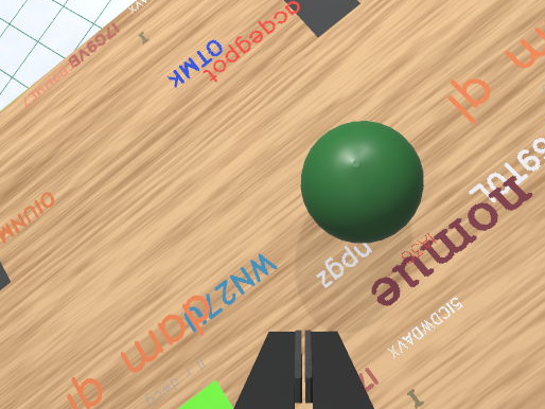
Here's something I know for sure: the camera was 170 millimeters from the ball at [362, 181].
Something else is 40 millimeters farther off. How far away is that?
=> 210 millimeters
